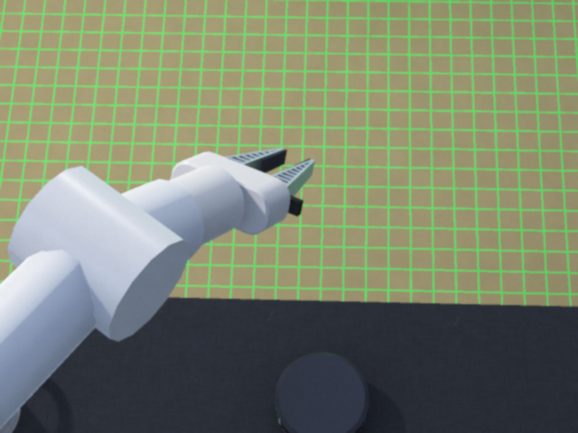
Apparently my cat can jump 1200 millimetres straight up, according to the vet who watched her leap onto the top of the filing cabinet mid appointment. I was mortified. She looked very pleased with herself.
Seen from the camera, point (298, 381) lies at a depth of 1075 millimetres.
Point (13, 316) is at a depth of 661 millimetres.
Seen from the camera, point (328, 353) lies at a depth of 1088 millimetres.
